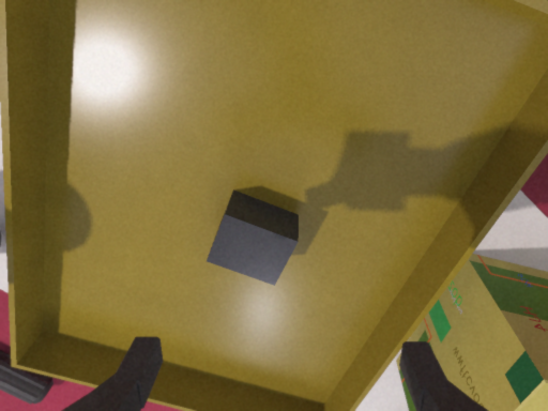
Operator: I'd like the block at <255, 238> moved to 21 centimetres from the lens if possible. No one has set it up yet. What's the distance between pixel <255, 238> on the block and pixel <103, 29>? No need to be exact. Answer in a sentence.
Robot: My estimate is 12 centimetres.
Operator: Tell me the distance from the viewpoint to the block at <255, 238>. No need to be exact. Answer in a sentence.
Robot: It's 20 centimetres away.
